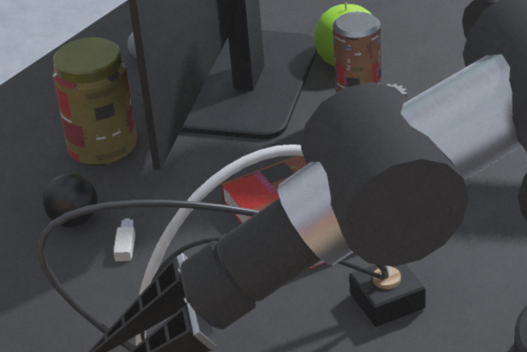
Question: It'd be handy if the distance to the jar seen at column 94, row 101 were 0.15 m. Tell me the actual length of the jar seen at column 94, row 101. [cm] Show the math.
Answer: Distance from the camera ≈ 147.1 cm
Edge pixels: (83, 39), (106, 163)
Size in the image = √((106 - 83)² + (163 - 39)²) = 126 px
Focal length ≈ 1320 px
Physical size = distance from the camera · size in the image / focal length = 147.1 · 126 / 1320 = 14.0 cm
